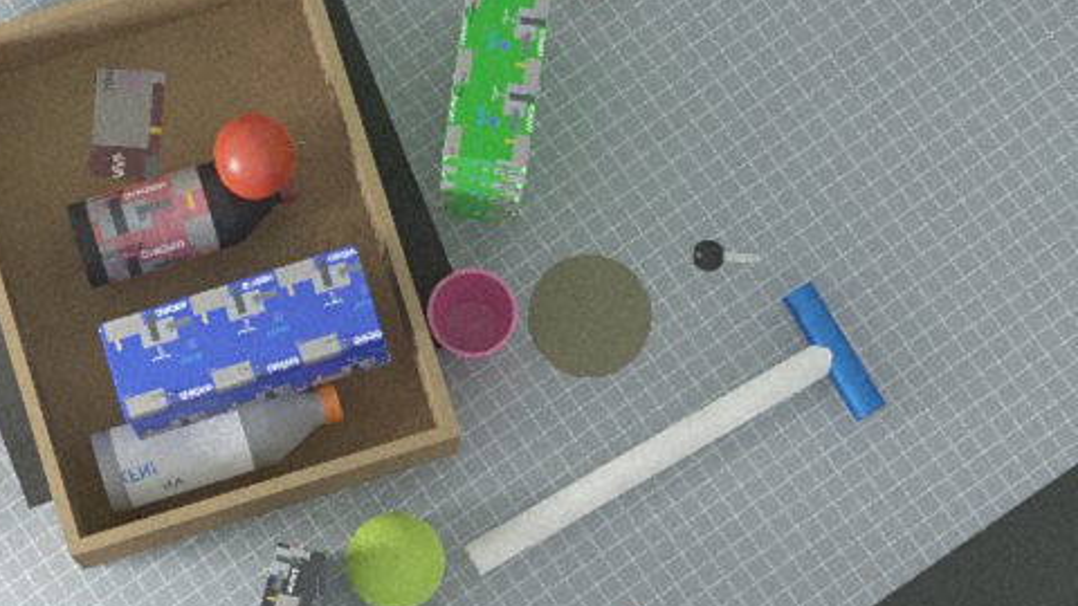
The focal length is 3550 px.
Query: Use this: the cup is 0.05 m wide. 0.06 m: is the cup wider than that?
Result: no
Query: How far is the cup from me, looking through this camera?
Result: 2.09 m
